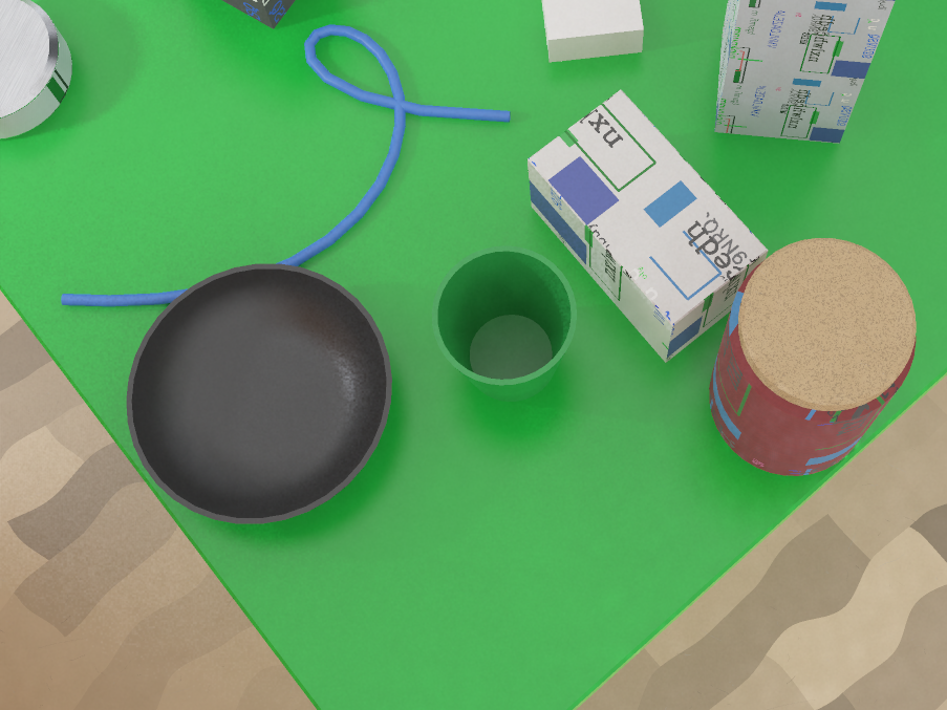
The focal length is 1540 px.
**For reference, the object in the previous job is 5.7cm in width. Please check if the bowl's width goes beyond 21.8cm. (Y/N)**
N

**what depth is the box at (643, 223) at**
It's roughly 81.3cm from the lens.

